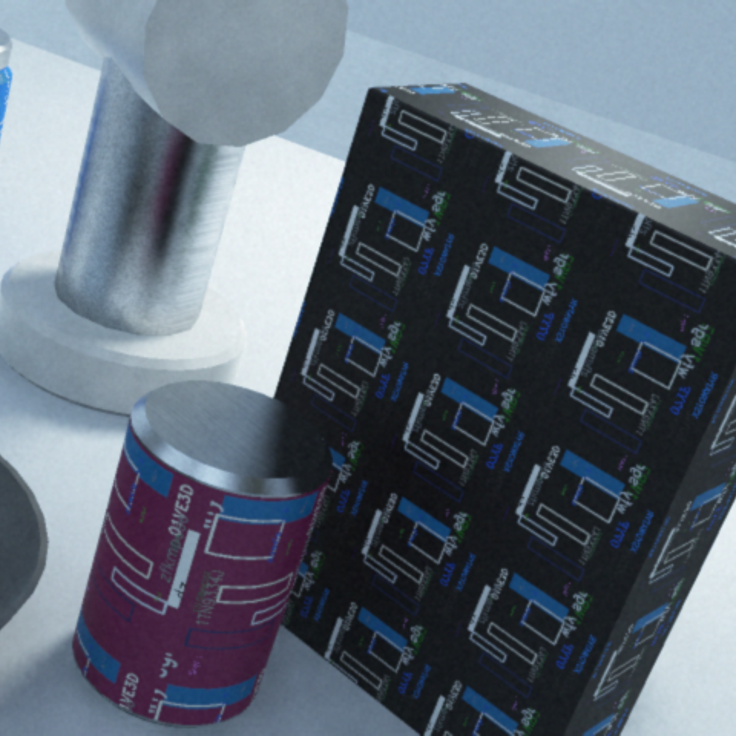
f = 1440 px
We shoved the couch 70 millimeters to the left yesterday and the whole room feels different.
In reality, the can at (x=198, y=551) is 70 millimeters wide.
